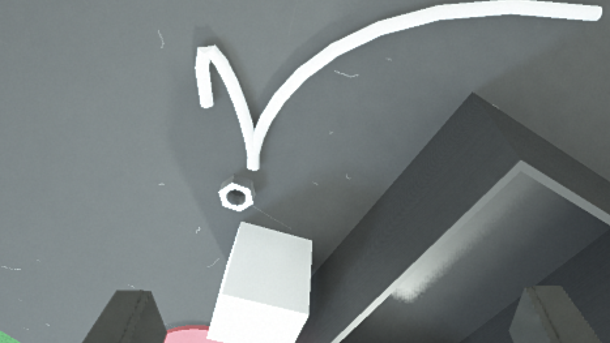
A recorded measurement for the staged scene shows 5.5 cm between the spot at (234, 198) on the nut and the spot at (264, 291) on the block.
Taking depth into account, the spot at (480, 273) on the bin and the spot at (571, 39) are 15 cm apart.
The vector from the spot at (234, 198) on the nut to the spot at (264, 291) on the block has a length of 5.5 cm.
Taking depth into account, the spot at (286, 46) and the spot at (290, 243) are 11.7 cm apart.
